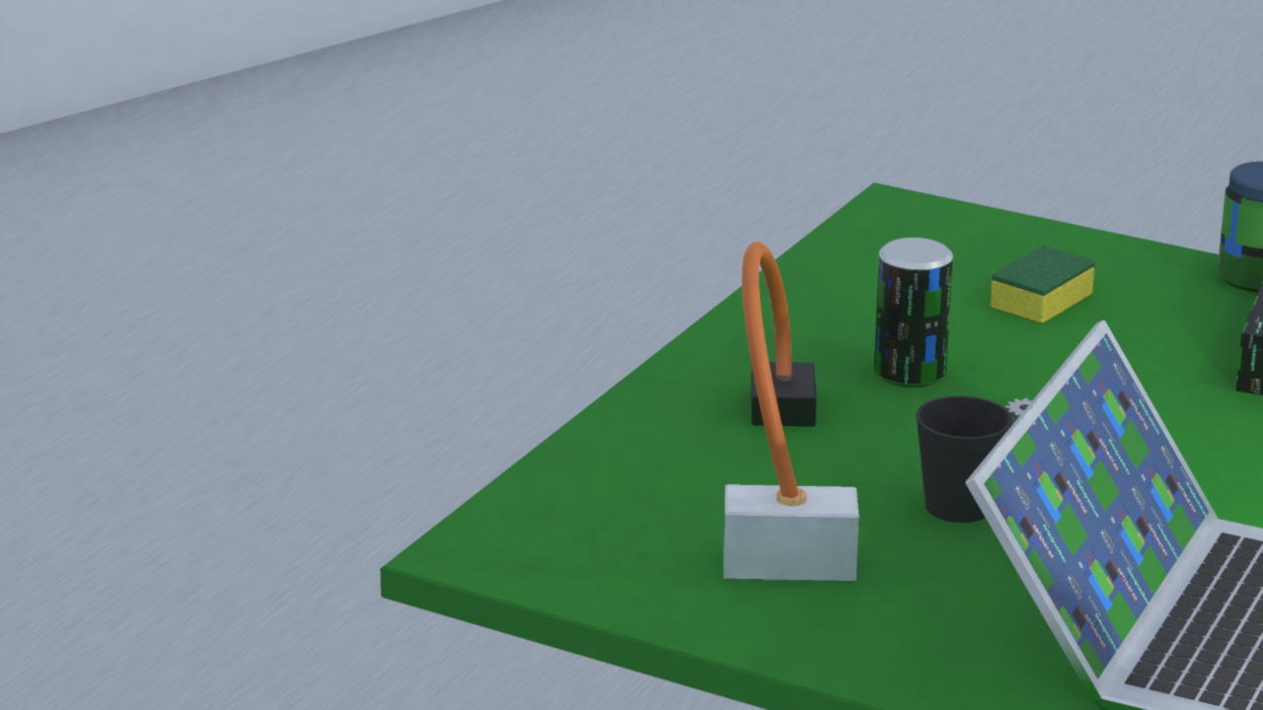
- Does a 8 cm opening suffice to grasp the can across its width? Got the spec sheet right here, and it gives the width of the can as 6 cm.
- yes
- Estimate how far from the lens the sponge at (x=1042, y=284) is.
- 276 cm
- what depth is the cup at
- 240 cm
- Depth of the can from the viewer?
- 262 cm
